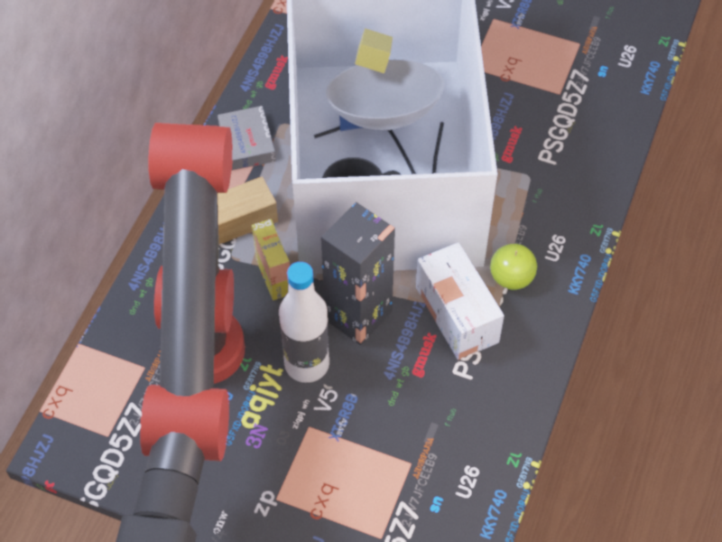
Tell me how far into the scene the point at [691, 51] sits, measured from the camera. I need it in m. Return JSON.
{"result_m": 2.91}
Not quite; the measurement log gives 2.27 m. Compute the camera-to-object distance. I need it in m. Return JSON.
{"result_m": 2.27}
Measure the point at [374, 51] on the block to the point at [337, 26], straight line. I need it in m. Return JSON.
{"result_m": 0.11}
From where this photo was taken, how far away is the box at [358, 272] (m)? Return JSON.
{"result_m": 1.3}
